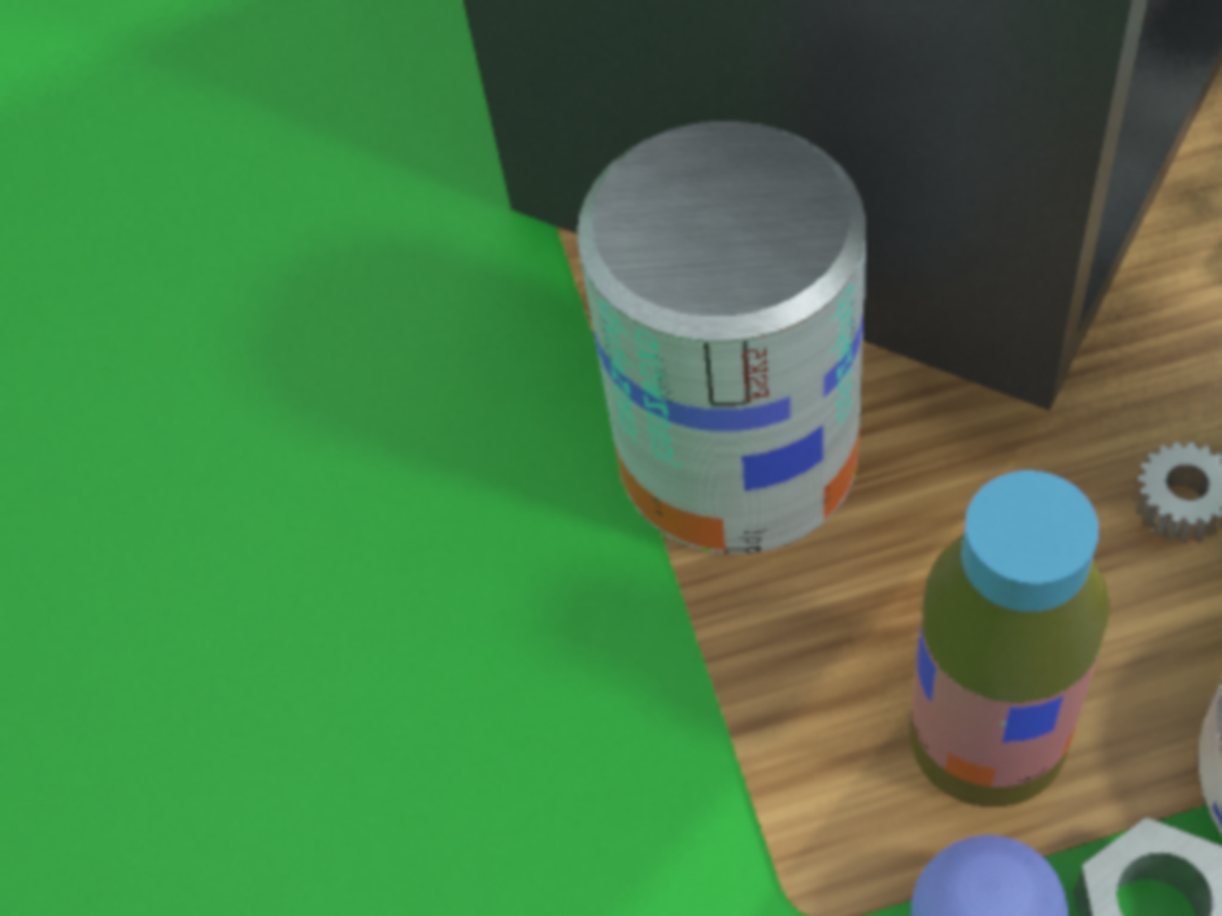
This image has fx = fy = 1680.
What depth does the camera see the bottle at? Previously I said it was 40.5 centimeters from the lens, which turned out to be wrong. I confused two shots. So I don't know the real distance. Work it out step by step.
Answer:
Real span ~ 4.3 cm
Opposite edges: (922, 614), (1094, 663)
Apparent span = sqrt((1094 - 922)**2 + (663 - 614)**2) = 179 px
Distance = focal length * real span / apparent span = 1680 * 4.3 / 179 = 40.4 cm
